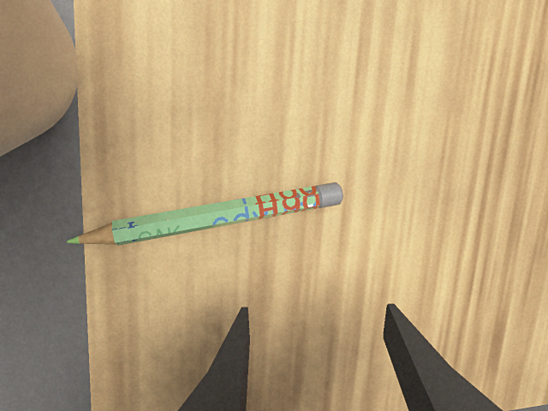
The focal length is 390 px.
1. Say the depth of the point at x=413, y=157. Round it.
0.17 meters
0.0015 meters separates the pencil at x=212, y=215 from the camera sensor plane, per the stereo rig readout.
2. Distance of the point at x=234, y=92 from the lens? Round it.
0.14 meters
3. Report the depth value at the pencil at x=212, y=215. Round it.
I think there's been a mix-up: it looks like 0.14 meters, not 0.0015 meters.
